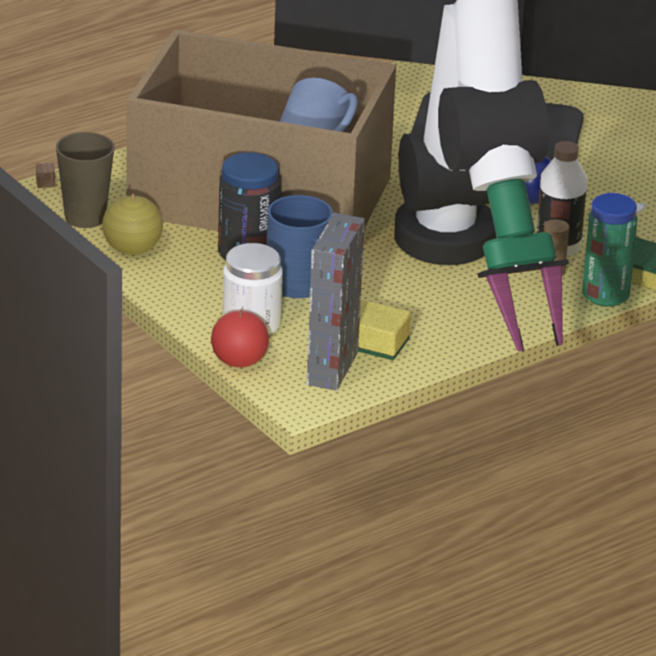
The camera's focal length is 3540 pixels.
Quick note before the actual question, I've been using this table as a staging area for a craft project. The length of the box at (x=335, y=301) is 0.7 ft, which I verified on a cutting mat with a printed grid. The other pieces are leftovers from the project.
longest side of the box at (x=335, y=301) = 0.7 ft
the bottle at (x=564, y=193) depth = 14.7 ft
